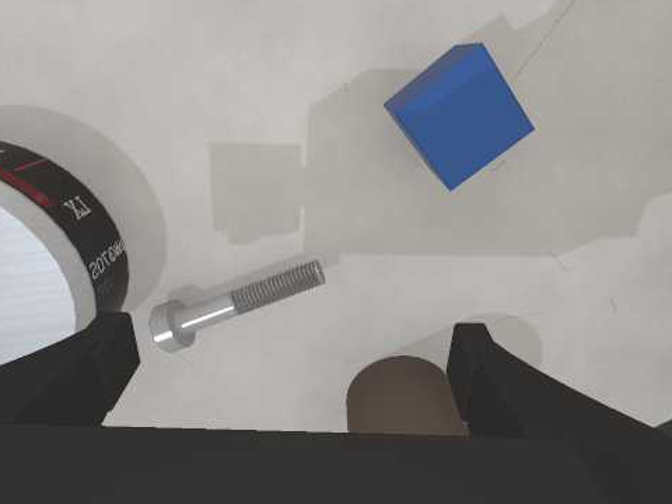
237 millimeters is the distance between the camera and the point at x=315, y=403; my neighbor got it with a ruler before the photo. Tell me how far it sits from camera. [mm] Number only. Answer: 237
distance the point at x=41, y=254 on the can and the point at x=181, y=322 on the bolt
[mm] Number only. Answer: 62
